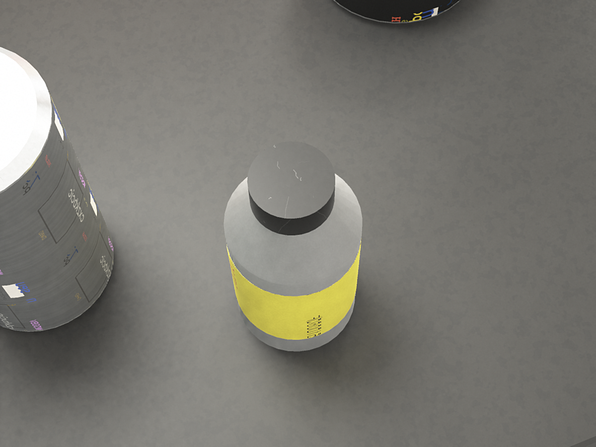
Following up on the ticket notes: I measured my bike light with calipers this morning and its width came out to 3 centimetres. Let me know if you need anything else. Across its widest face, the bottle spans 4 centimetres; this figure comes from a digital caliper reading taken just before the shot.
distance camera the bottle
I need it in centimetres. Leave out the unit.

27.5

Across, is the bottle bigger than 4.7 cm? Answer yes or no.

no

